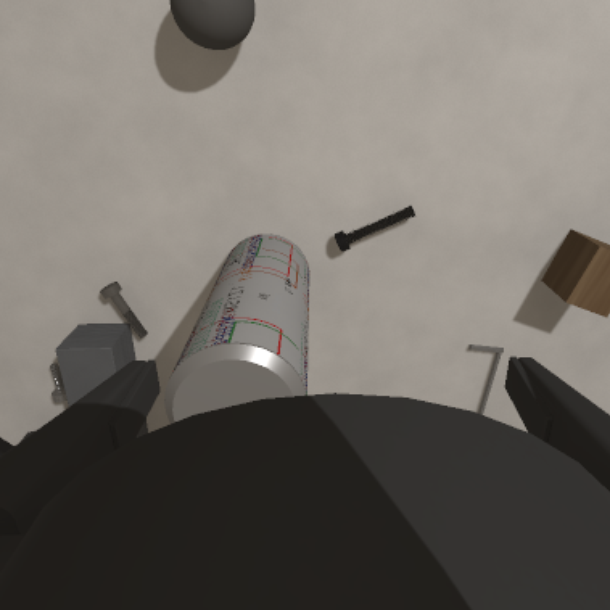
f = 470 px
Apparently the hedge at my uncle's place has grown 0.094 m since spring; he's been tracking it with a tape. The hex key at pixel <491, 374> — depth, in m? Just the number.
0.332
